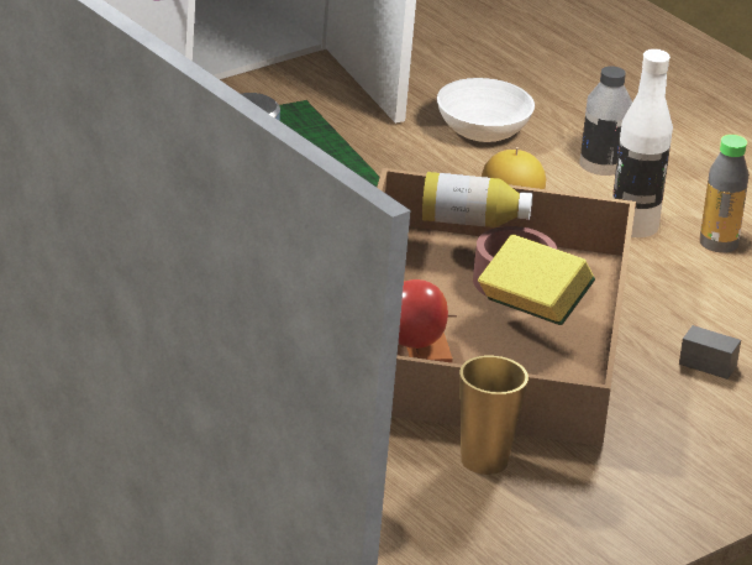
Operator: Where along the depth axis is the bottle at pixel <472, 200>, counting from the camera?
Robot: approximately 3.71 metres
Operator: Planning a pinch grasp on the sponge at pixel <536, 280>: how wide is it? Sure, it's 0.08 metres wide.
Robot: 0.08 metres
